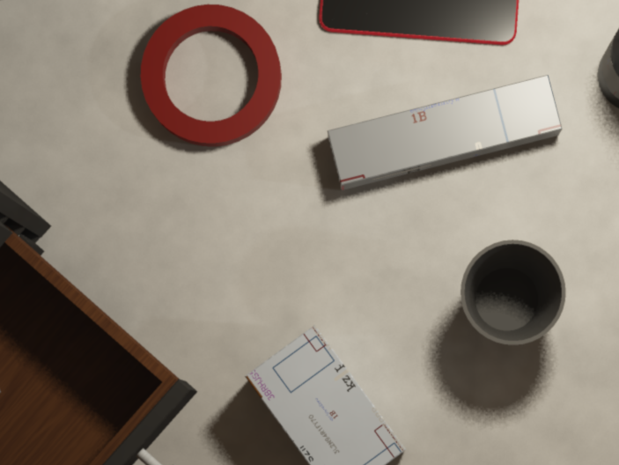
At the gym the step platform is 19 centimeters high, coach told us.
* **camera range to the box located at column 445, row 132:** 199 centimeters
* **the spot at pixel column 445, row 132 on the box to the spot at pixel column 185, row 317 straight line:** 25 centimeters
